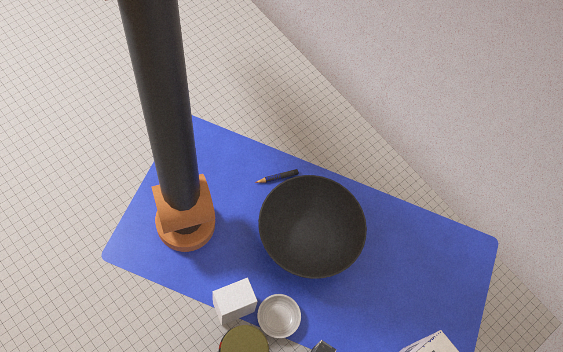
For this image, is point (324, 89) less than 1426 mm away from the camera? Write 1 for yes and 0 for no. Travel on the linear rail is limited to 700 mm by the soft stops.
1

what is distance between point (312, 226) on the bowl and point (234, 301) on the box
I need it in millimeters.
235

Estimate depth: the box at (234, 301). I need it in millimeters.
918

